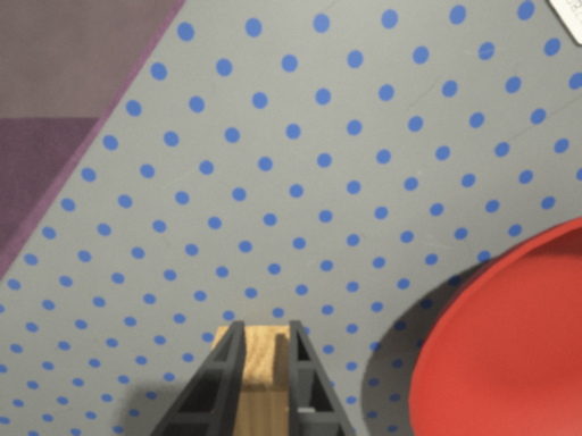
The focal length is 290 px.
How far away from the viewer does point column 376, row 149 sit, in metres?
About 0.113 m from the camera.
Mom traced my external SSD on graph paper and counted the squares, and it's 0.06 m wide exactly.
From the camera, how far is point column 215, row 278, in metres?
Roughly 0.13 m.
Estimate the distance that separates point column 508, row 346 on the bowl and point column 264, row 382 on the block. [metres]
~0.117 m
